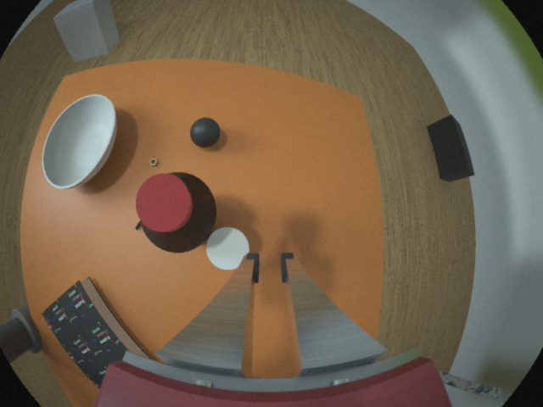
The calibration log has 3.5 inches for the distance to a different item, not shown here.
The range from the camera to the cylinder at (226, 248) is 6.7 inches.
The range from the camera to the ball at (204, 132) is 8.1 inches.
